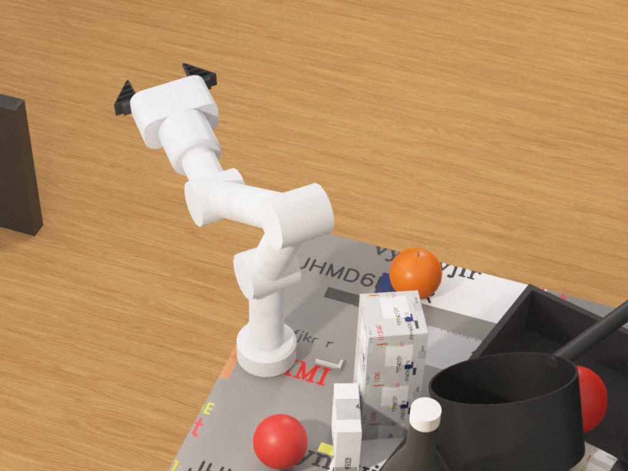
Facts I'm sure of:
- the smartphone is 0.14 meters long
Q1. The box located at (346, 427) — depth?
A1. It's 1.56 meters away.

